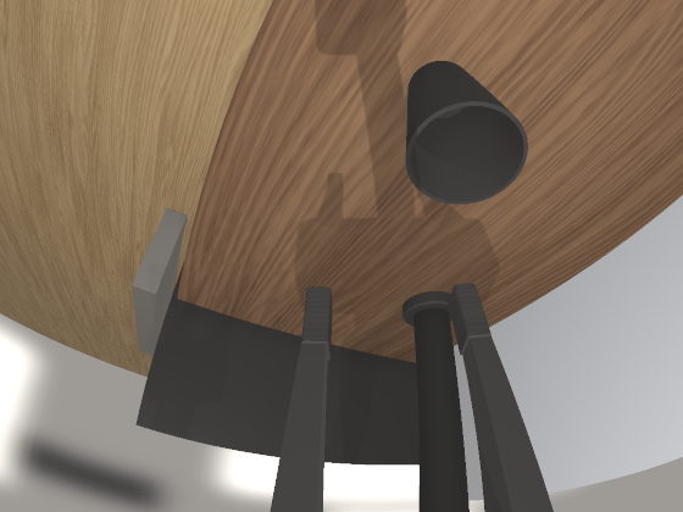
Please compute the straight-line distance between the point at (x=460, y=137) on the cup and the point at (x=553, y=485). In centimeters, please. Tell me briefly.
Around 62.3 centimetres.
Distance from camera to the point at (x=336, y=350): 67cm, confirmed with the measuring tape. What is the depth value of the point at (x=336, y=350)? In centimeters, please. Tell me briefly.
The camera is 67 centimetres from the point at (x=336, y=350).
